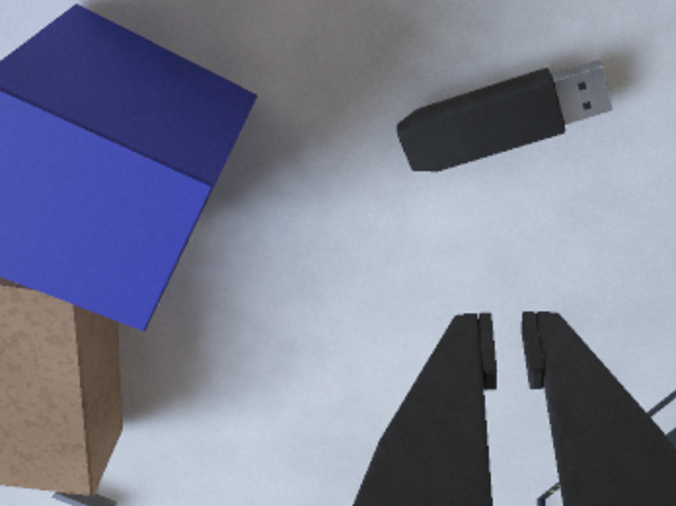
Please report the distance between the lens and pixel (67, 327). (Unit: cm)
19.8
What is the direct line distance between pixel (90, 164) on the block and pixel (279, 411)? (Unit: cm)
12.6
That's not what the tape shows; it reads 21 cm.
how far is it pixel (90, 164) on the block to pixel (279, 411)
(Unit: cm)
21
